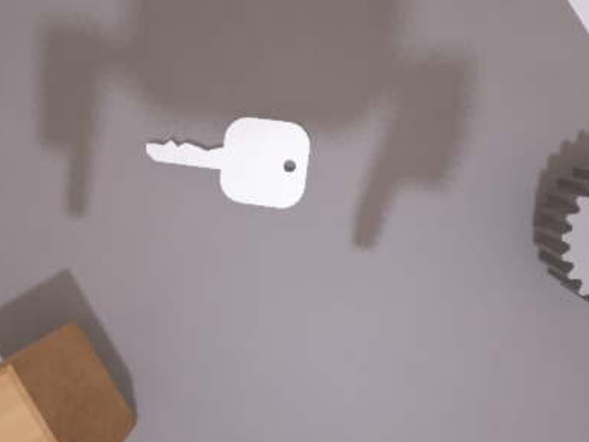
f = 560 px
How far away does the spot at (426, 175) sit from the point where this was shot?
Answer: 6.5 inches
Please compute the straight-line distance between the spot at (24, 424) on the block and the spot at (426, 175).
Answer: 5.1 inches
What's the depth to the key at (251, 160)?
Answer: 6.5 inches
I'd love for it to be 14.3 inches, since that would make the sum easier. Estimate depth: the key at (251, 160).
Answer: 6.5 inches
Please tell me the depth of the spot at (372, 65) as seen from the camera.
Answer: 6.4 inches
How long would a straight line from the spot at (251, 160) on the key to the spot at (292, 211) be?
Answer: 0.8 inches
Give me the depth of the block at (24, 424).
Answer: 5.6 inches
